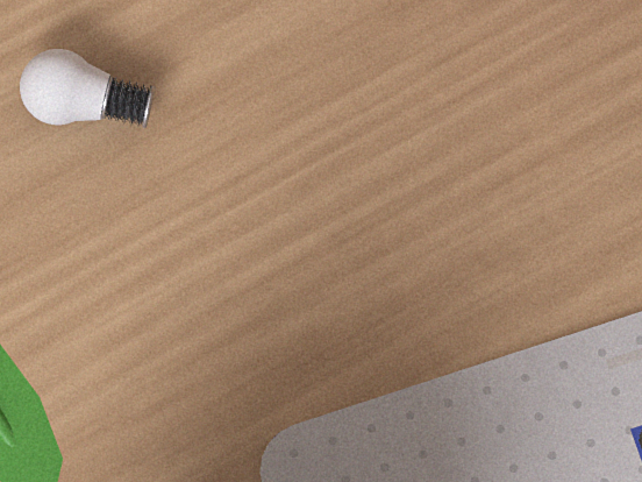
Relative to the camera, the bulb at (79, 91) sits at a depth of 555 mm.
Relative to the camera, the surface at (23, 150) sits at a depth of 569 mm.
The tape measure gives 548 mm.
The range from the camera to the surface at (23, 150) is 548 mm.
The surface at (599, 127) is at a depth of 560 mm.
